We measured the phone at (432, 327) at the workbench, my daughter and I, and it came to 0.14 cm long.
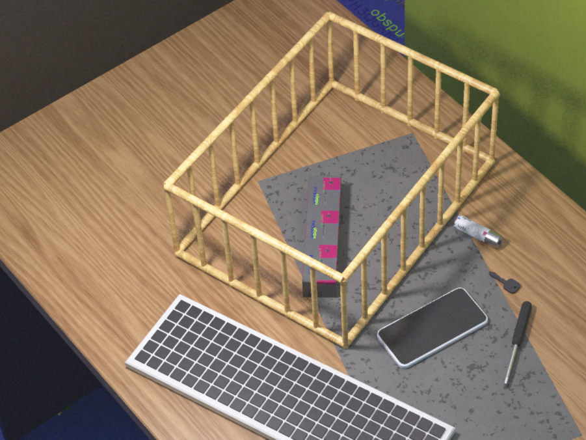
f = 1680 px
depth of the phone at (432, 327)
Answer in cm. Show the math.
0.14 cm can't be right, so I'll go by the picture.
Actual span ~ 14.3 cm
Edge pixels: (387, 351), (475, 303)
Apparent span = sqrt((475 - 387)**2 + (351 - 303)**2) = 100 px
Depth = focal length * actual span / apparent span = 1680 * 14.3 / 100 = 240.2 cm
